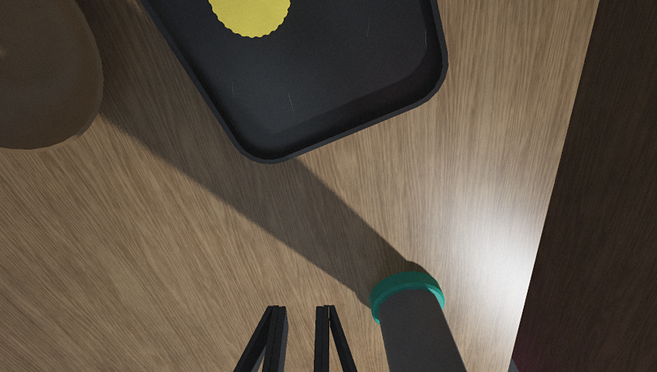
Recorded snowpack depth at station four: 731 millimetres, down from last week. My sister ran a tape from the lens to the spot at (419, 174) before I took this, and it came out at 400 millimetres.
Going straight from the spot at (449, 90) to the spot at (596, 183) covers 705 millimetres.
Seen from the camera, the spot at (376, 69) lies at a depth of 326 millimetres.
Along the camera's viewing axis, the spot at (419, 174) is 400 millimetres out.
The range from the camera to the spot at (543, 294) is 1129 millimetres.
